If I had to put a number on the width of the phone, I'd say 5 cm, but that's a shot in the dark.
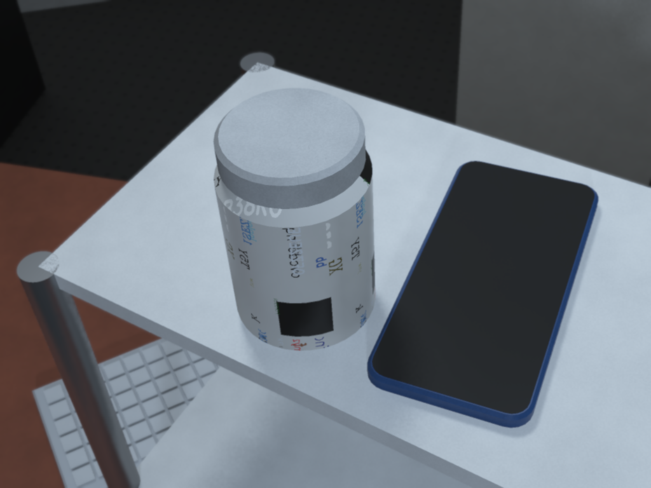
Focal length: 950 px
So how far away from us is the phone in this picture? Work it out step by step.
Actual size: about 6.8 cm
Edge pixels: (412, 265), (565, 312)
Apparent size = sqrt((565 - 412)^2 + (312 - 265)^2) = 160 px
Distance = focal length * actual size / apparent size = 950 * 6.8 / 160 = 40.4 cm
